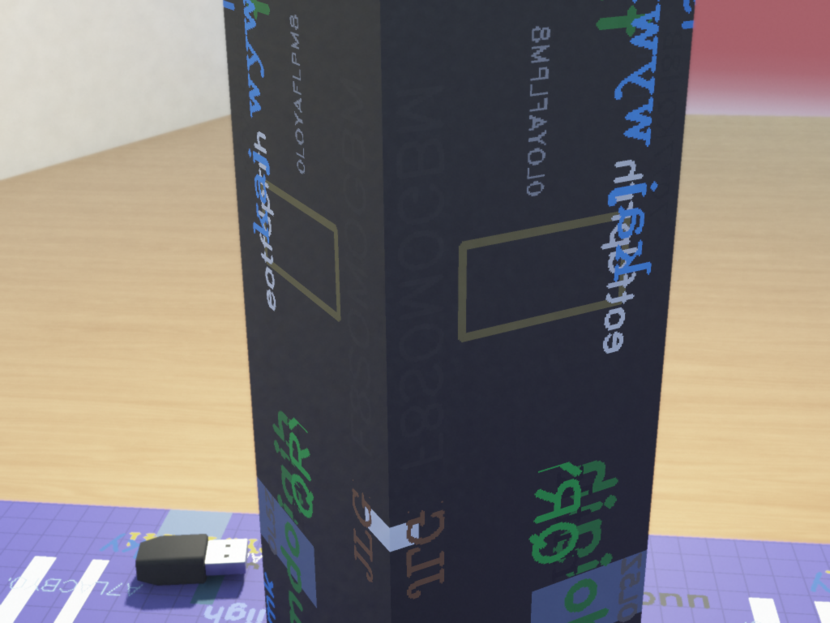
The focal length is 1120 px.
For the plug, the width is 0.6 inches.
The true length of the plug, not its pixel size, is 1.3 inches.
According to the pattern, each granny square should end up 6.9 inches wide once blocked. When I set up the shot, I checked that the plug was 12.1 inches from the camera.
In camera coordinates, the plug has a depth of 12.1 inches.
